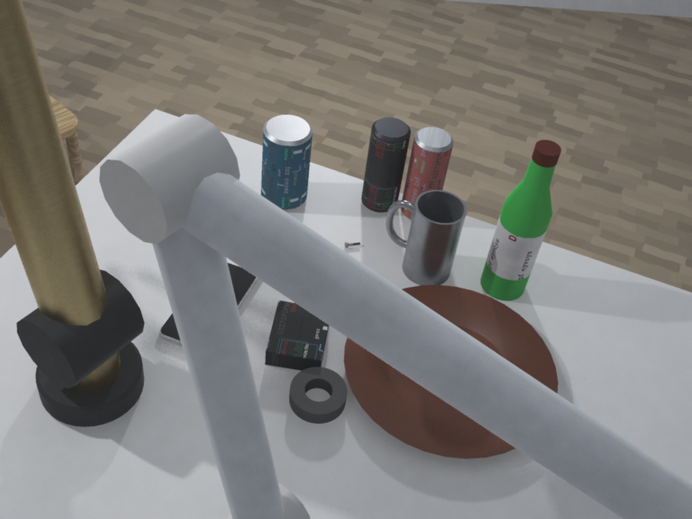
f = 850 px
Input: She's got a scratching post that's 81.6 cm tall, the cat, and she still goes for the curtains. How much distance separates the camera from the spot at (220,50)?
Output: 310.2 cm.
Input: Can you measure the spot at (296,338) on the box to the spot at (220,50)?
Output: 229.9 cm.
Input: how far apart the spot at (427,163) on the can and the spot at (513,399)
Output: 68.4 cm.
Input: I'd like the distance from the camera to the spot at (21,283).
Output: 105.7 cm.
